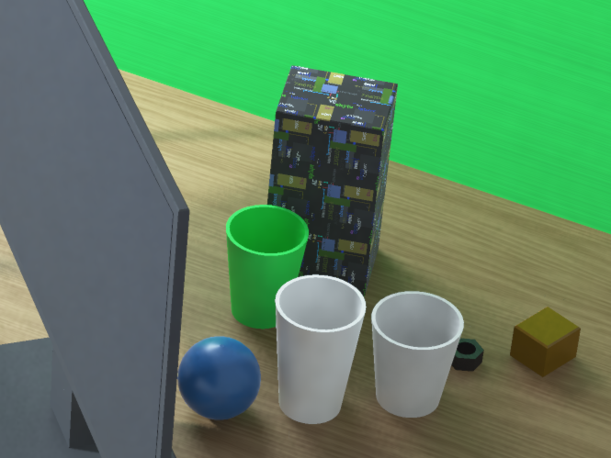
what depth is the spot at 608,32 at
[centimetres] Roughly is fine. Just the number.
313
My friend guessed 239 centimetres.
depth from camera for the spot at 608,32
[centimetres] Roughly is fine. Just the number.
313
